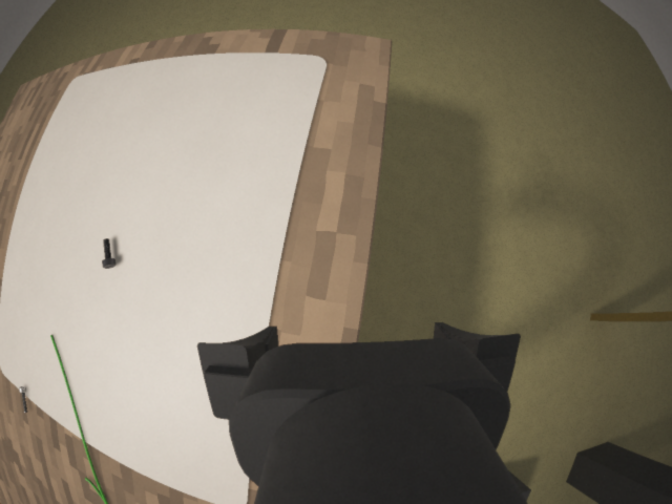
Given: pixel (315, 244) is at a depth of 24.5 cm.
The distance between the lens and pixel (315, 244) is 24.5 cm.
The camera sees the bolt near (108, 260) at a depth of 22.2 cm.
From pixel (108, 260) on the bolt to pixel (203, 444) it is 19.8 cm.
